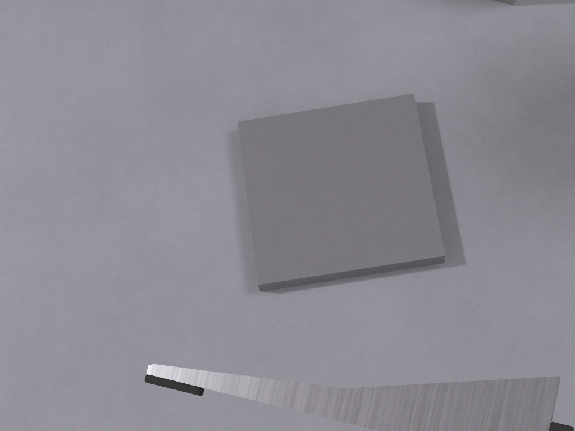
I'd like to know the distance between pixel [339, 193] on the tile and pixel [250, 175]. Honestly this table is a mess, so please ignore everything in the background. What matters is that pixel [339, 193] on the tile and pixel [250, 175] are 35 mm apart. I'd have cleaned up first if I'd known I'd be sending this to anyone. 35 mm
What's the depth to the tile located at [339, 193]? 487 mm
